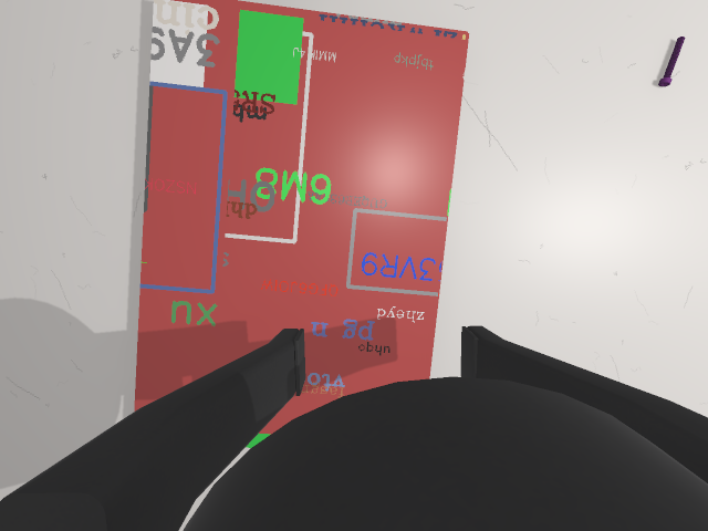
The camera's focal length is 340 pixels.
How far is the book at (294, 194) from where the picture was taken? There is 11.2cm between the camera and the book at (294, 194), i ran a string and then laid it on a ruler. 11.2cm
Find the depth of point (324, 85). 11cm
